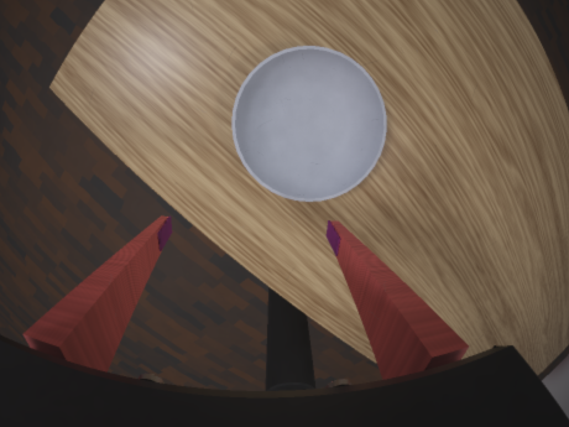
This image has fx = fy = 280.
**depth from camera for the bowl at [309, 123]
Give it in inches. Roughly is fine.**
11in

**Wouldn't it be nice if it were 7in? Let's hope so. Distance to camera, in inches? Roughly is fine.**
11in

